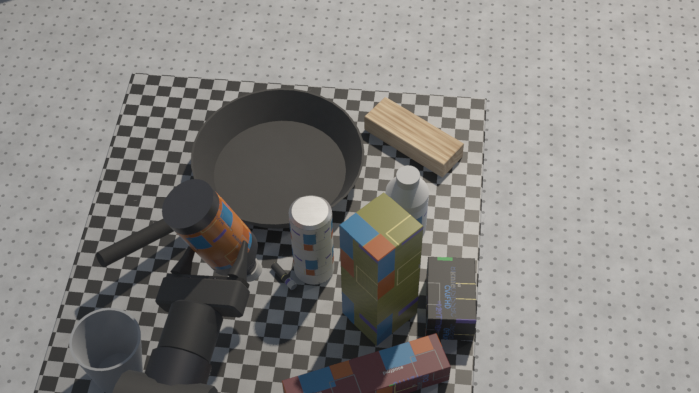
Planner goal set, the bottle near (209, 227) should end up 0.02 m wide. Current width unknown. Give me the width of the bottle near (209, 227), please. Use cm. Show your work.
Distance from the camera ≈ 123.6 cm
Edges: (195, 252), (235, 213)
Span in pixels = √((235 − 195)² + (252 − 213)²) = 56 px
Focal length ≈ 1080 px
Physical span = distance from the camera × span in pixels ÷ focal length = 123.6 × 56 ÷ 1080 = 6.4 cm
